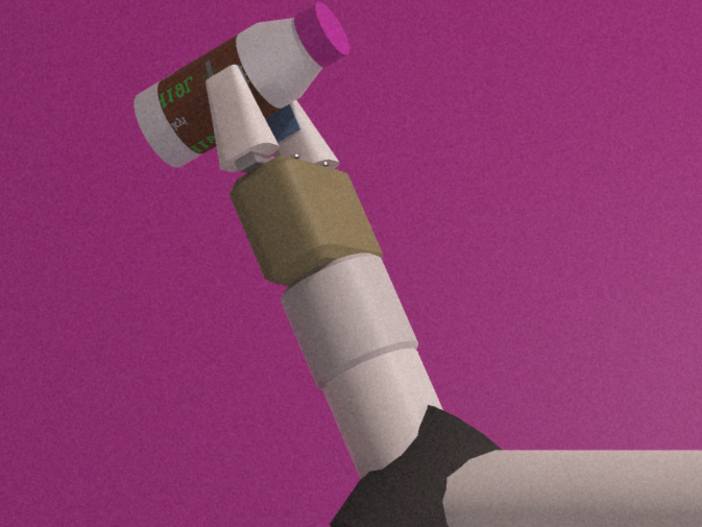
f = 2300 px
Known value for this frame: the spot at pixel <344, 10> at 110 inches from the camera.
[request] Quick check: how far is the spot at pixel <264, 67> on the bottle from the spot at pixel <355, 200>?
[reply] 4 inches
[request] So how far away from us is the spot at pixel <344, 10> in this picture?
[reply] 110 inches
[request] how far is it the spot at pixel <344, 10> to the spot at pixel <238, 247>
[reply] 13 inches
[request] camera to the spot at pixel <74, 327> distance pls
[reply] 104.5 inches
